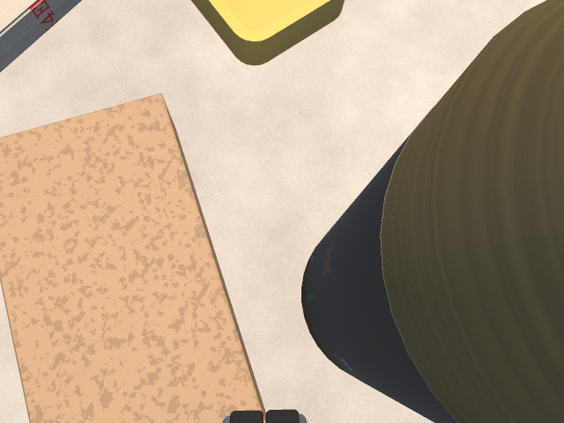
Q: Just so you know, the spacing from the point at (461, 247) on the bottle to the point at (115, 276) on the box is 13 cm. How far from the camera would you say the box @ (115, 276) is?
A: That's 15.1 cm.
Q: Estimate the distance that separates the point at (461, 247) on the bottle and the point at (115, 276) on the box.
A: 13 cm
